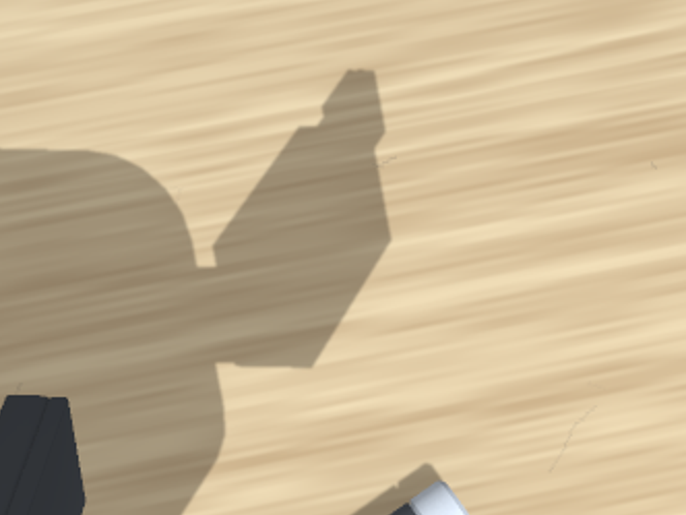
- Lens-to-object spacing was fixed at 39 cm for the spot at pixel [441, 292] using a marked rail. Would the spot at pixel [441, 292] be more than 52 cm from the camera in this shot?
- No
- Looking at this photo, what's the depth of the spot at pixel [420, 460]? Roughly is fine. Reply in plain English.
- Depth: 38 cm.
